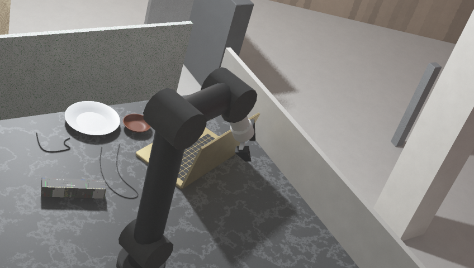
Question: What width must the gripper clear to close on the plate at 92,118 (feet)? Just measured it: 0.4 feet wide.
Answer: No need to estimate: it's 0.4 feet.

